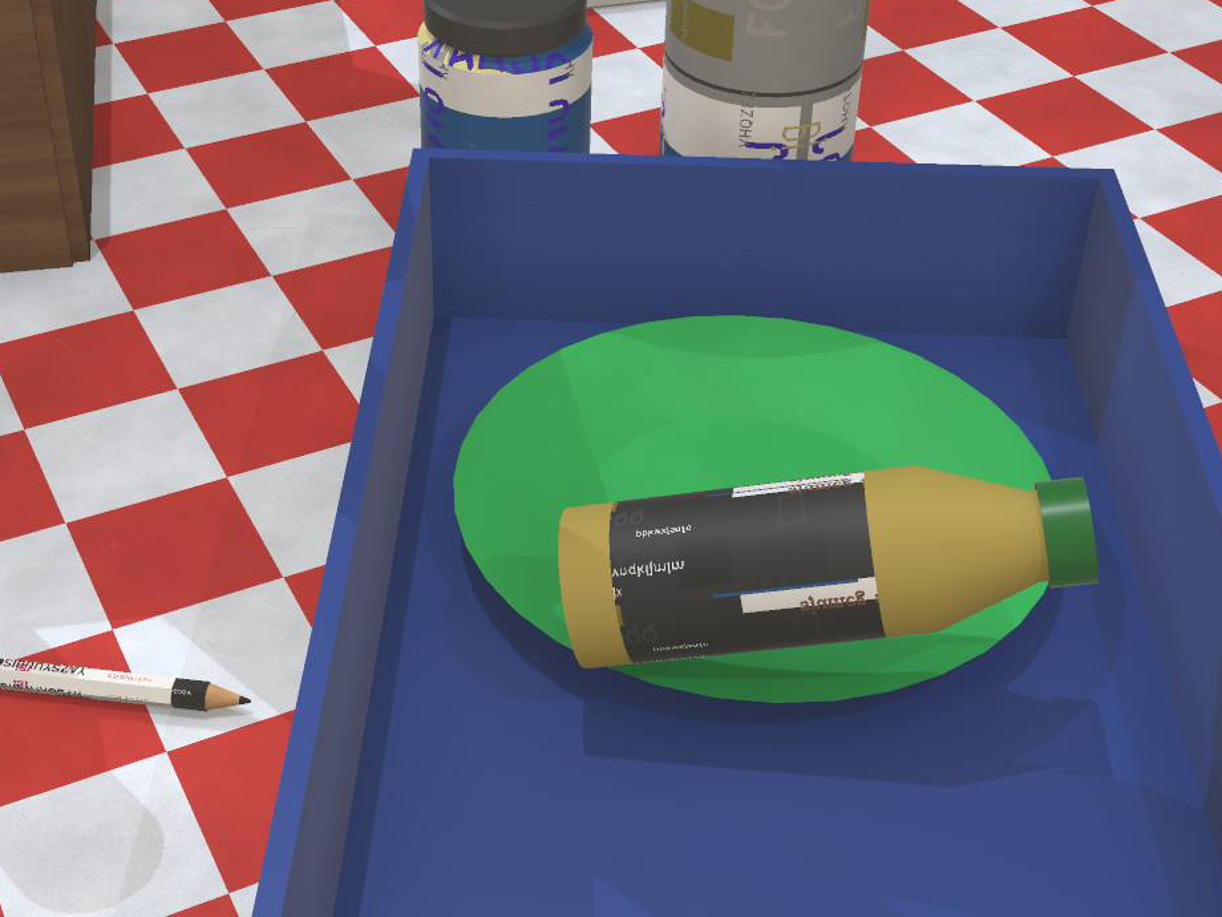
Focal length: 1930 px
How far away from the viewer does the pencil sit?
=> 59.5 centimeters
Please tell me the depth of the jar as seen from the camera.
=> 74.8 centimeters
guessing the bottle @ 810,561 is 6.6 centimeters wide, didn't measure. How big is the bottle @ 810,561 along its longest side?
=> 14.8 centimeters
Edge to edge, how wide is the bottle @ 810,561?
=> 4.7 centimeters
